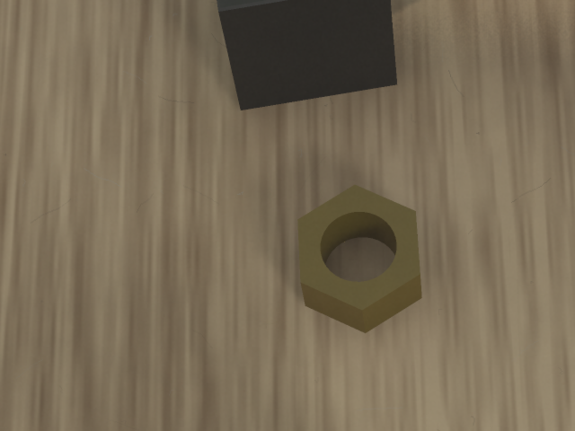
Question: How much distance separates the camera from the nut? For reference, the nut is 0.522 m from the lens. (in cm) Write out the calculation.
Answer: Distance from the camera = 52.2 cm (given)
There's nothing to calculate: the depth is 52.2 cm.
